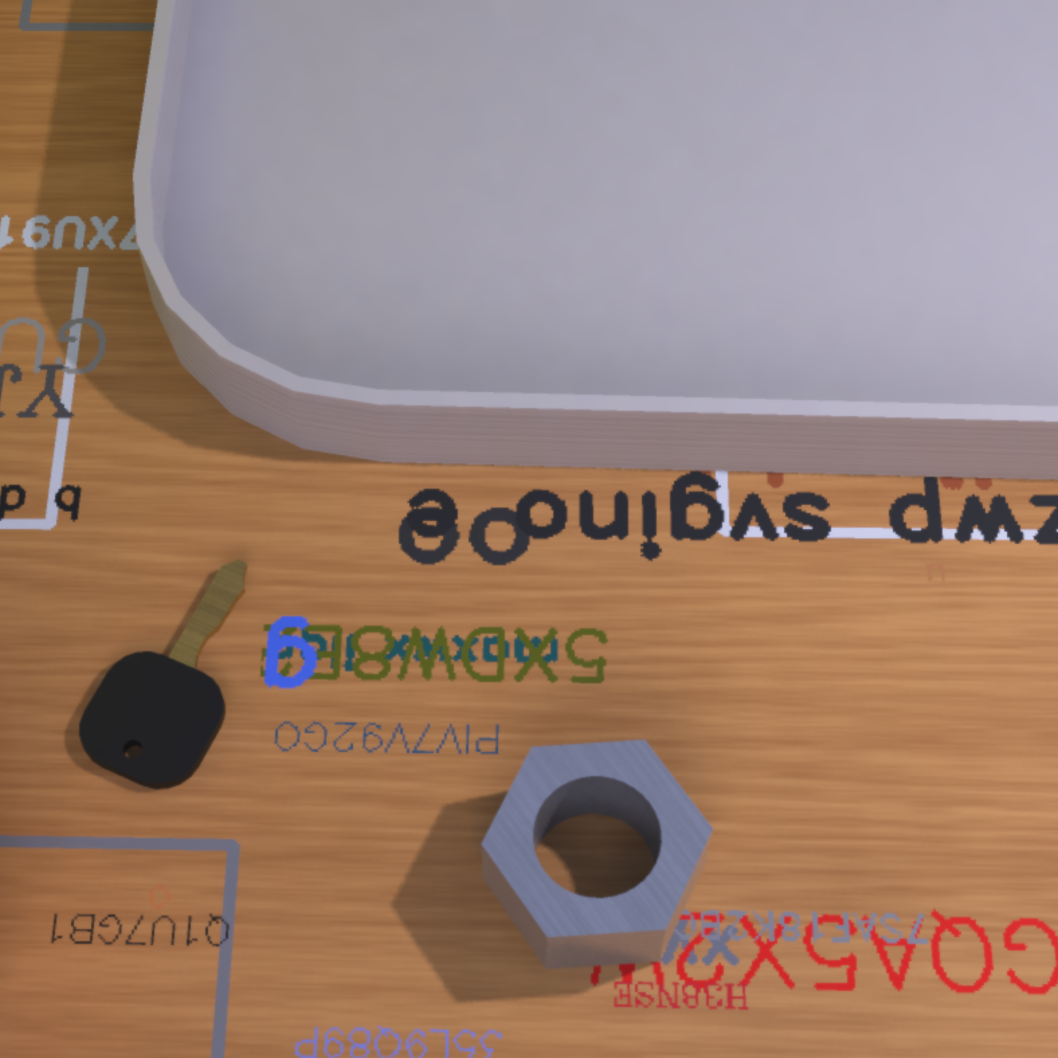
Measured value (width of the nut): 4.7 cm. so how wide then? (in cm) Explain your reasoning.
Physical size = 4.7 cm (given)
So the width is 4.7 cm.
